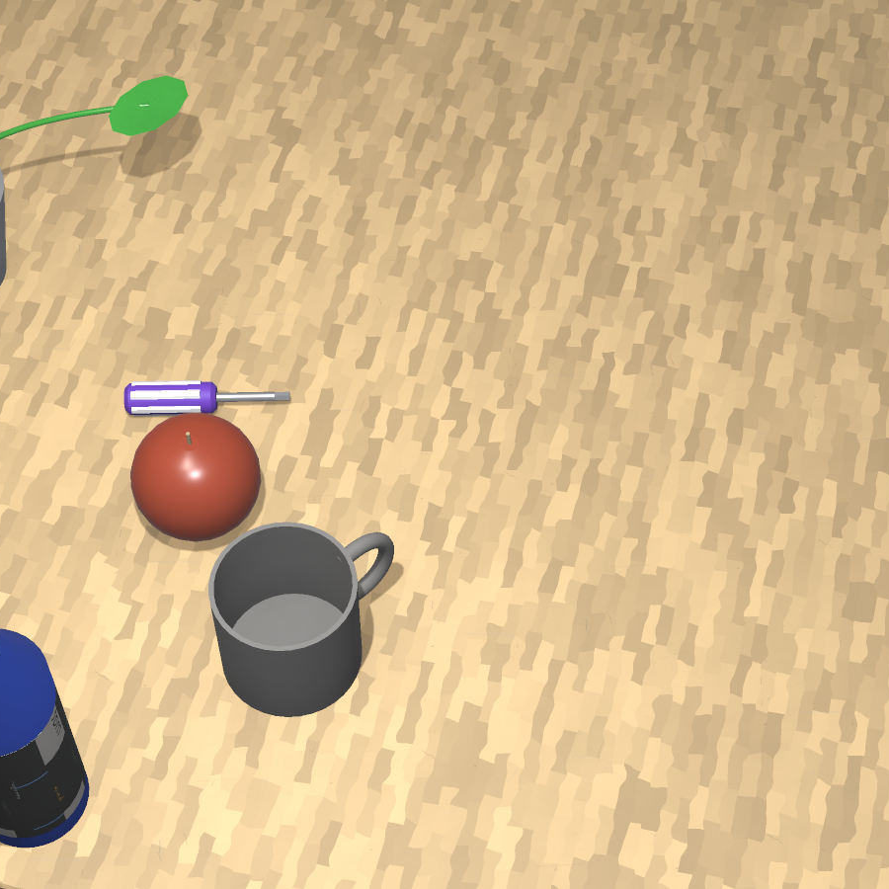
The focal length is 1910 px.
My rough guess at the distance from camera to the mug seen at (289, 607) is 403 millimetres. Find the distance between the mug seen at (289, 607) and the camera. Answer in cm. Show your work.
Physical size ~ 9.2 cm
Opposite edges: (211, 610), (359, 628)
Size in pixels = sqrt((359 - 211)**2 + (628 - 610)**2) = 149 px
Distance from the camera = focal length * physical size / size in pixels = 1910 * 9.2 / 149 = 117.9 cm
